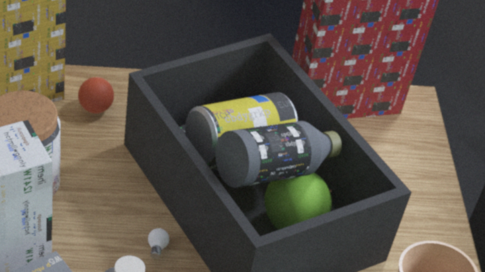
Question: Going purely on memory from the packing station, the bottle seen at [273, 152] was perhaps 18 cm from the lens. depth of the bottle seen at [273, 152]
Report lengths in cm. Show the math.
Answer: Actual span ≈ 6.1 cm
Opposite edges: (274, 124), (282, 179)
Span in pixels = √((282 − 274)² + (179 − 124)²) = 56 px
Focal length ≈ 1060 px
Depth = focal length × actual span ÷ span in pixels = 1060 × 6.1 ÷ 56 = 115.5 cm
